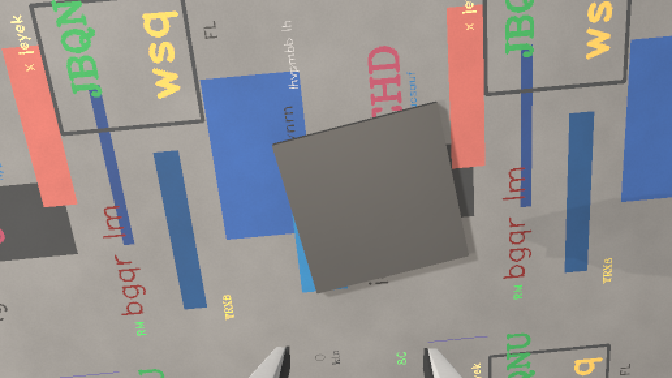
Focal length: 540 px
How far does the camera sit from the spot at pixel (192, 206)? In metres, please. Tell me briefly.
The distance between the lens and the spot at pixel (192, 206) is 0.265 m.
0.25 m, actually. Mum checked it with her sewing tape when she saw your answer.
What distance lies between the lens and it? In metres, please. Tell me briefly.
The depth of the spot at pixel (192, 206) is 0.25 m.
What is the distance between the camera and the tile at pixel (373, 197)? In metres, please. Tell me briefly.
Measured from the camera, the tile at pixel (373, 197) is 0.245 m away.
